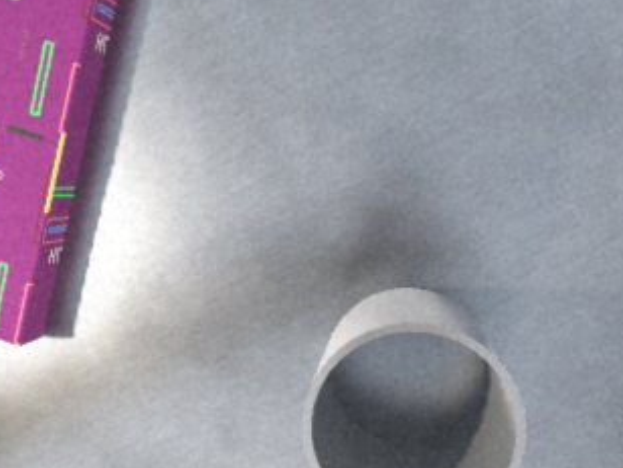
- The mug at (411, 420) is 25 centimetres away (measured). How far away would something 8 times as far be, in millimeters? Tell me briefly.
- It works out to 2000 mm.
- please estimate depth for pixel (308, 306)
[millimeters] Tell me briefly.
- 255 mm from the camera.
